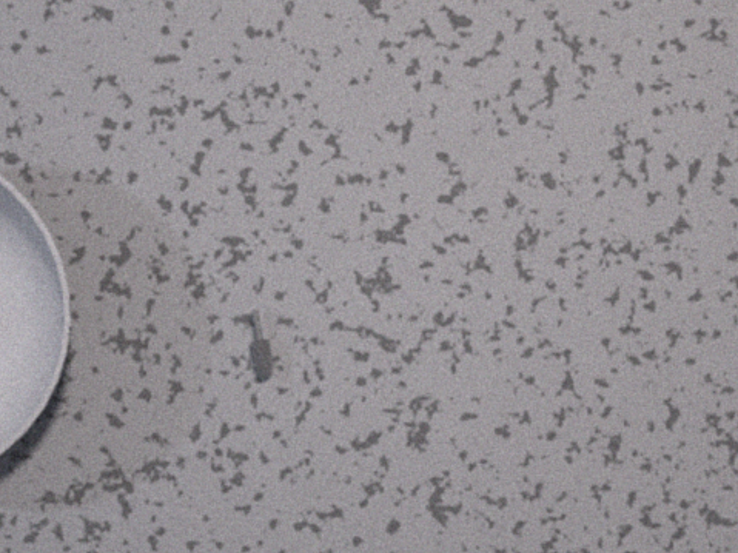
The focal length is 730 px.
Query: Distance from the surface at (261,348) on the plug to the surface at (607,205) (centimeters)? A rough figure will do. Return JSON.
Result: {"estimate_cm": 22}
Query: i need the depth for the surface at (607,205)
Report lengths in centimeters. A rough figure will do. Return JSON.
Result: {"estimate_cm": 44}
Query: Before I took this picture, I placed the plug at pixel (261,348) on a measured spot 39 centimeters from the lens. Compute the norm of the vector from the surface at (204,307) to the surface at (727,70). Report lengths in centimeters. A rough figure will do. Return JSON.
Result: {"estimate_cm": 31}
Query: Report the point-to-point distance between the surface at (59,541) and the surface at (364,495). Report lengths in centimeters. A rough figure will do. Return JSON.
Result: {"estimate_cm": 17}
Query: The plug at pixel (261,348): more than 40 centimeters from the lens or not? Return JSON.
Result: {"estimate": false}
